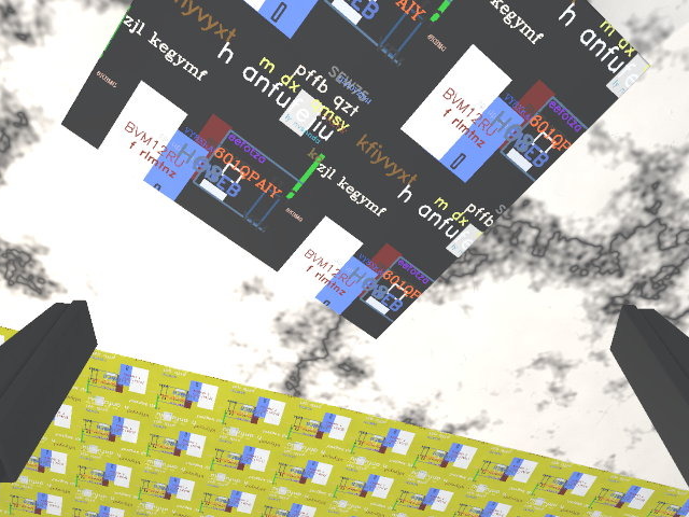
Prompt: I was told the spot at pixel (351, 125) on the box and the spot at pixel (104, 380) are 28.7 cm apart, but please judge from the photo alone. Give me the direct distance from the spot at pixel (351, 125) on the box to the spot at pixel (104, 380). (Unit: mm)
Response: Approximately 1375 millimetres.

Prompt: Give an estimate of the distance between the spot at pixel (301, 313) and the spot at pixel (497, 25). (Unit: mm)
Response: Approximately 239 millimetres.

